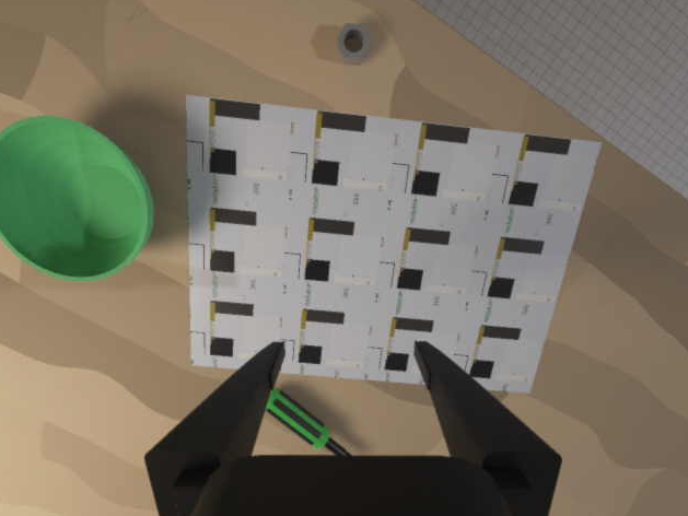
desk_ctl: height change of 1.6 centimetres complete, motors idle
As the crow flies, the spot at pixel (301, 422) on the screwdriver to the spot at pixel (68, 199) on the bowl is 24.5 centimetres.
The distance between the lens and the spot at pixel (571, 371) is 24.3 centimetres.
